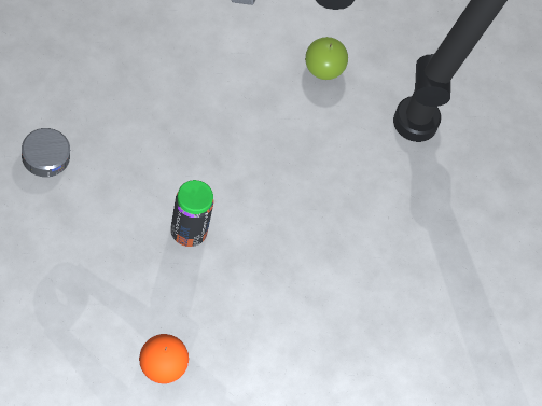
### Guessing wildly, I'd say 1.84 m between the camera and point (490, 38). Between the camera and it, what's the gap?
The camera is 2.84 m from point (490, 38).

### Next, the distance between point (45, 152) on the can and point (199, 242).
Estimated: 0.31 m.

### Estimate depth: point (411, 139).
Maybe 2.69 m.

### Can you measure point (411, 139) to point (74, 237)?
Roughly 0.65 m in a straight line.

